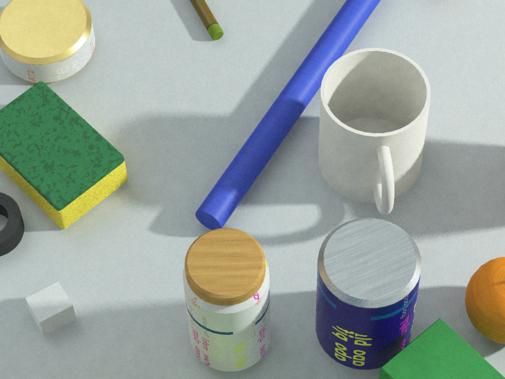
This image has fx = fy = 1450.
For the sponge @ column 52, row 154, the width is 7.8 cm.
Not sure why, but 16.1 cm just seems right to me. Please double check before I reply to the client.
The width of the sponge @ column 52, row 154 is 7.8 cm.
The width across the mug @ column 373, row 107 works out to 8.3 cm.
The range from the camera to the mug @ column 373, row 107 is 121.4 cm.
